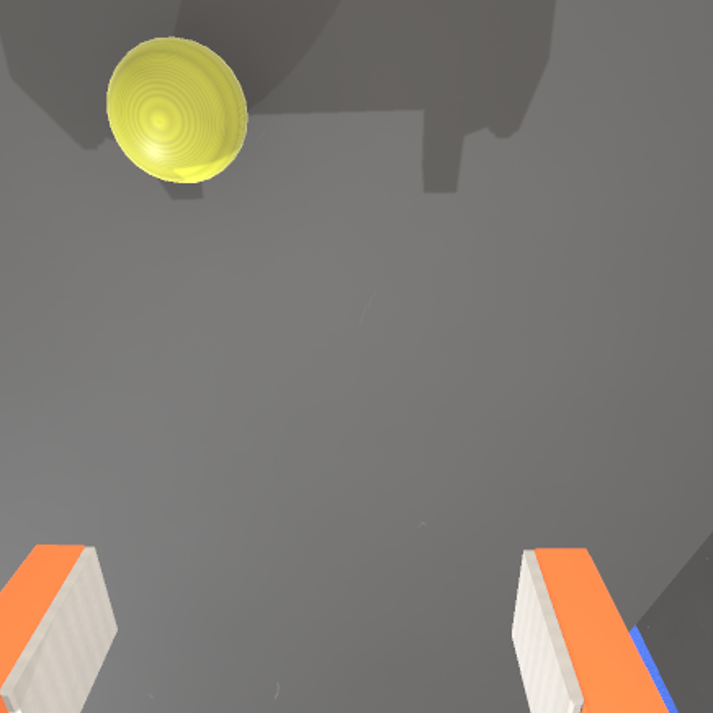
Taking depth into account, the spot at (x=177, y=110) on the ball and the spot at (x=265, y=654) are 27 centimeters apart.
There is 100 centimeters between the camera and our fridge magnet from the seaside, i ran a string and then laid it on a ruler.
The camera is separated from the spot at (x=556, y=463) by 25 centimeters.
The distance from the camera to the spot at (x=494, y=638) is 30 centimeters.
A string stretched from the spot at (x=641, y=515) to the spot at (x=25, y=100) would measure 29 centimeters.
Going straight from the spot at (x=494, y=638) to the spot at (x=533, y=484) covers 10 centimeters.
